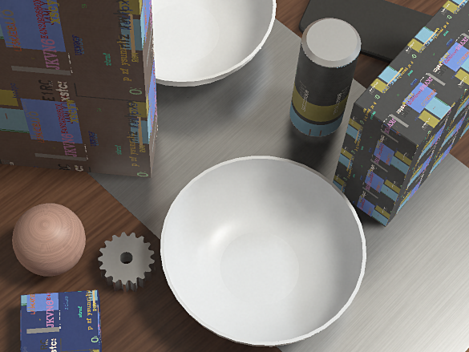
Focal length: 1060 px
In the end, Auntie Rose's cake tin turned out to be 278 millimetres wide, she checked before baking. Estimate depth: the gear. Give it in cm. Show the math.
True span ≈ 5.1 cm
Endpoints: (99, 262), (154, 262)
Apparent span = 154 - 99 = 55 px
Depth = focal length * true span / apparent span = 1060 * 5.1 / 55 = 98.3 cm
